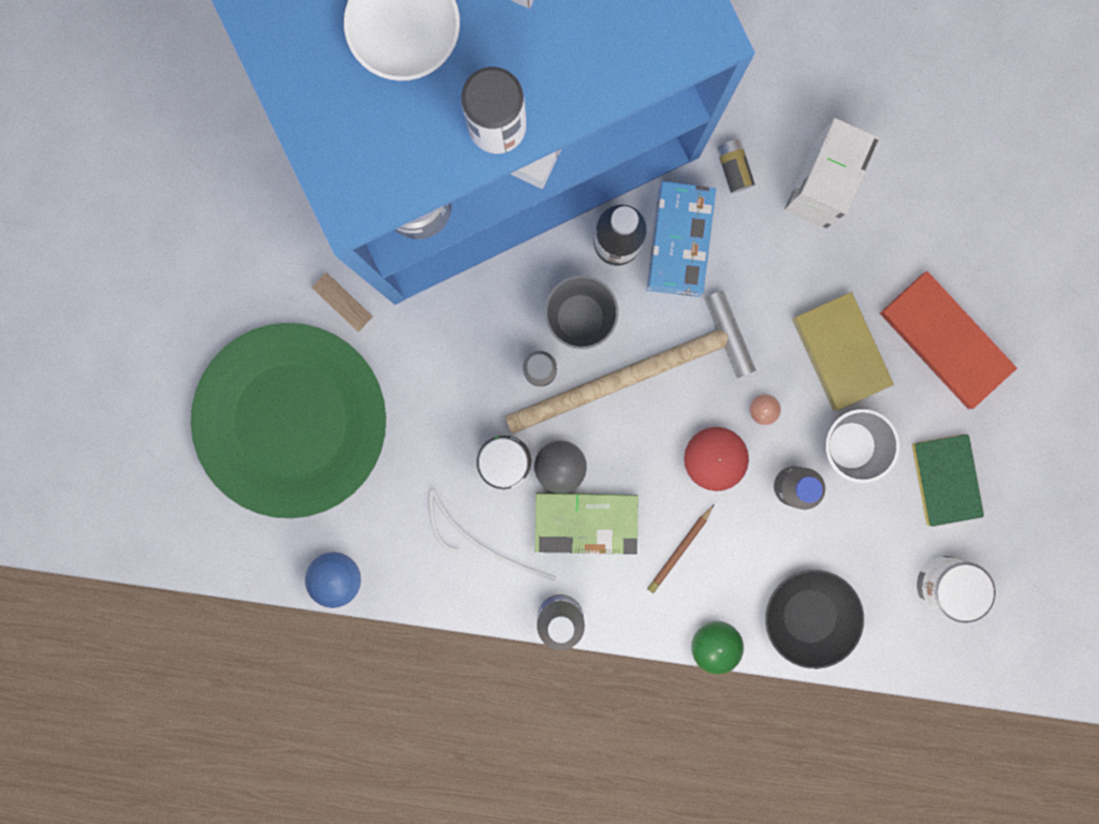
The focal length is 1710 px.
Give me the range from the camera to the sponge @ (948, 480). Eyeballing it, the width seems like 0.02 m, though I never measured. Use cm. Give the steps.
Real size ≈ 7.3 cm
Opposite edges: (919, 485), (976, 475)
Size in the image = √((976 - 919)² + (485 - 475)²) = 58 px
Depth = focal length · real size / size in the image = 1710 · 7.3 / 58 = 215.2 cm
